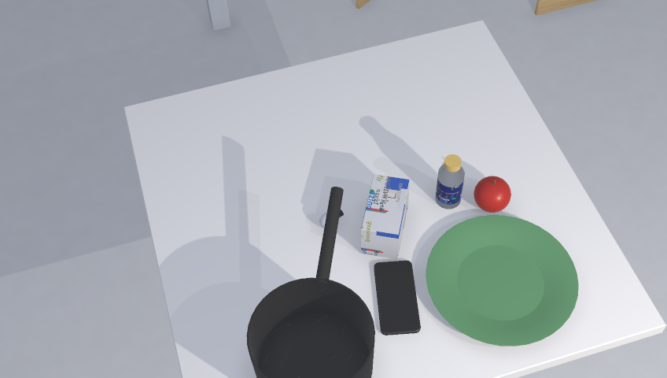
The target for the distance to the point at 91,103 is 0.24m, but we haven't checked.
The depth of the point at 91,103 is 2.92m.
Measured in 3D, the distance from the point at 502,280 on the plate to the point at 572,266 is 0.12m.
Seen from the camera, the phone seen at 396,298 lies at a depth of 1.48m.
